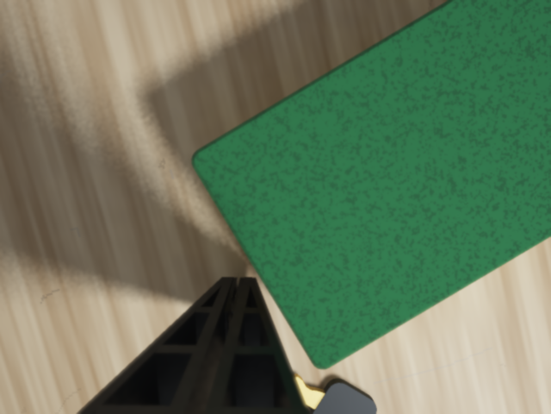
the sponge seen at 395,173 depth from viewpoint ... 102 mm
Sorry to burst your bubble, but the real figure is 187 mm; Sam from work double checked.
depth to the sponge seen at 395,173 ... 187 mm
